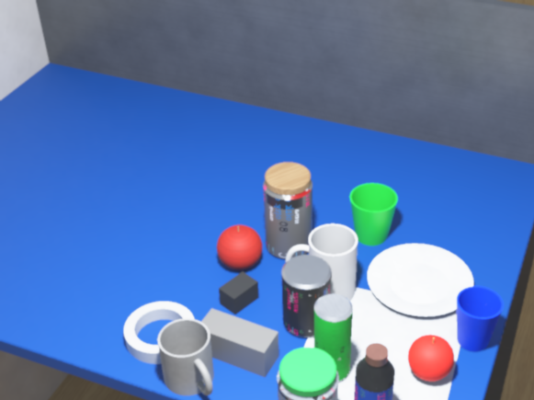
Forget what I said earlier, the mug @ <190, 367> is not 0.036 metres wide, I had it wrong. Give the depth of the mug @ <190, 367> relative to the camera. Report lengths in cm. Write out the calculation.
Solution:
Physical size ≈ 7.1 cm
Endpoints: (161, 360), (212, 355)
Size in pixels = √((212 - 161)² + (360 - 355)²) = 51 px
Focal length ≈ 830 px
Distance = focal length · physical size / size in pixels = 830 · 7.1 / 51 = 115.5 cm
